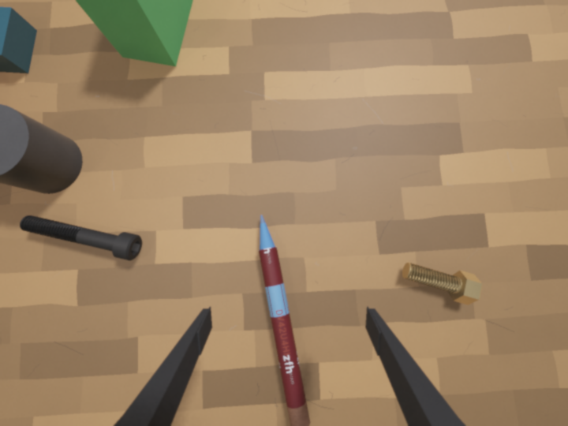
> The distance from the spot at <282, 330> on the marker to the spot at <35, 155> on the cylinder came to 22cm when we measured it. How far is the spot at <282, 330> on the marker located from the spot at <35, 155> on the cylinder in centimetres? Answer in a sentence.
The answer is 22cm.
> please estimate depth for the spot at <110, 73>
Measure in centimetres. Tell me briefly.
25.6cm from the camera.
